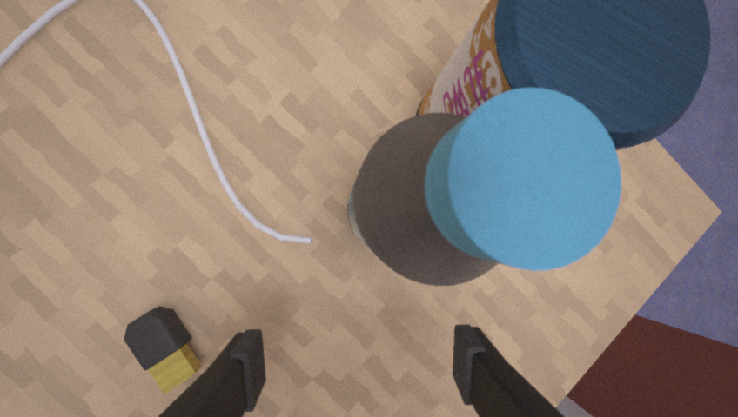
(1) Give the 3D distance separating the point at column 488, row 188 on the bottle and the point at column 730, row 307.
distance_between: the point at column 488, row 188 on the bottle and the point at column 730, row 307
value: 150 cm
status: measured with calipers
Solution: 150 cm
